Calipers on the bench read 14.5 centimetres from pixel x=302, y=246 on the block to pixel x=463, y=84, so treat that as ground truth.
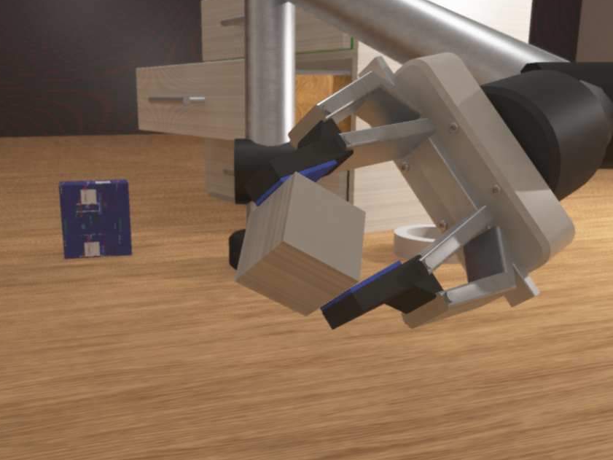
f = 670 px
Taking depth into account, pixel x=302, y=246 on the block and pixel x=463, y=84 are 14.5 centimetres apart.
